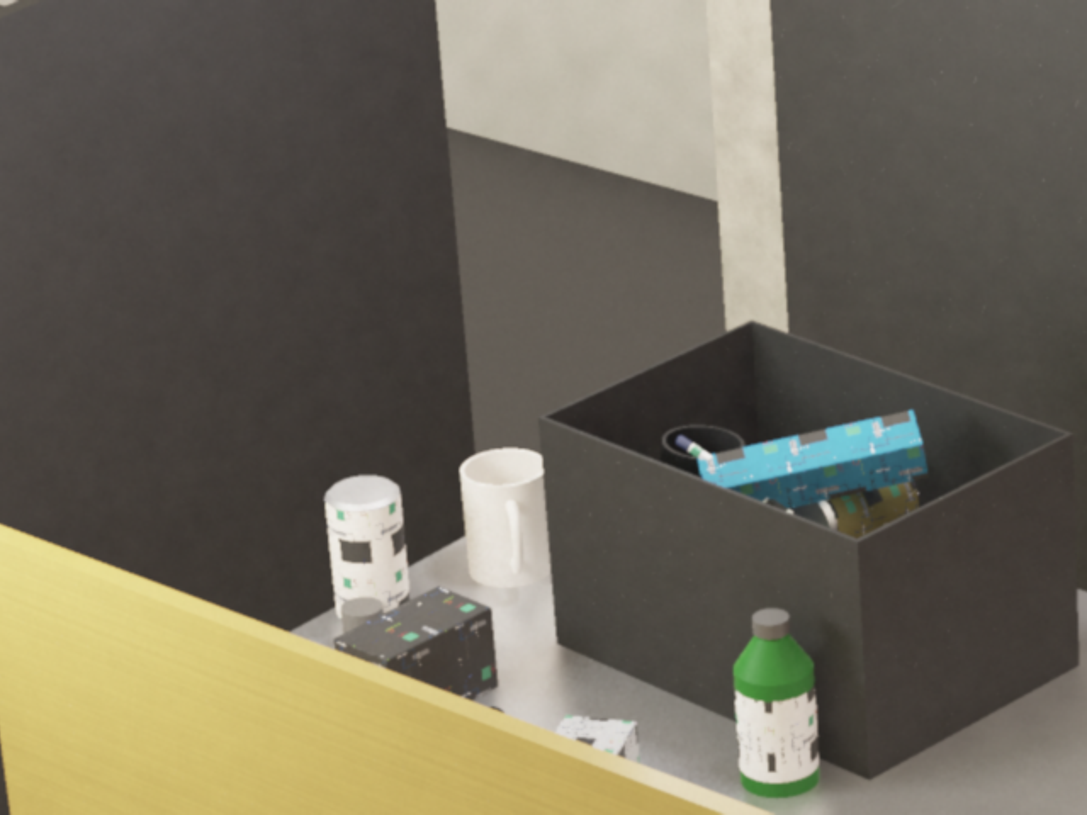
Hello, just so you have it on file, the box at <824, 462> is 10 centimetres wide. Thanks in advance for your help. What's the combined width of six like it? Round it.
That would be 60 centimetres.
